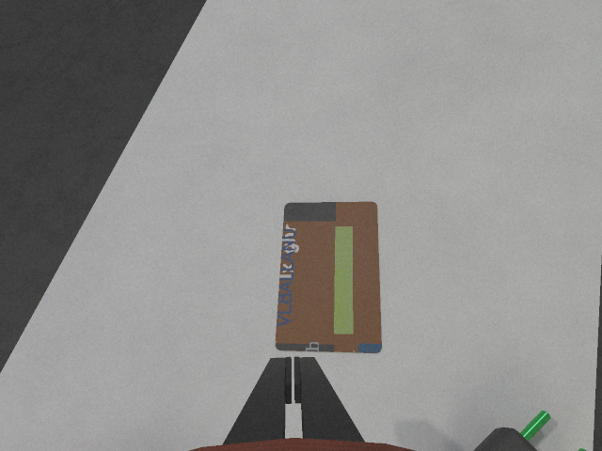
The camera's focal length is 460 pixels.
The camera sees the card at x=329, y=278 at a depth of 0.248 m.
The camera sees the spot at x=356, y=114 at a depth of 0.296 m.
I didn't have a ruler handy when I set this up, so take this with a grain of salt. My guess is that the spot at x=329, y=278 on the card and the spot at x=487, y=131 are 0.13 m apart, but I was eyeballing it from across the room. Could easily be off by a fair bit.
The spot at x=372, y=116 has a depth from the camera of 0.294 m.
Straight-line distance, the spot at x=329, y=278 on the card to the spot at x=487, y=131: 0.134 m.
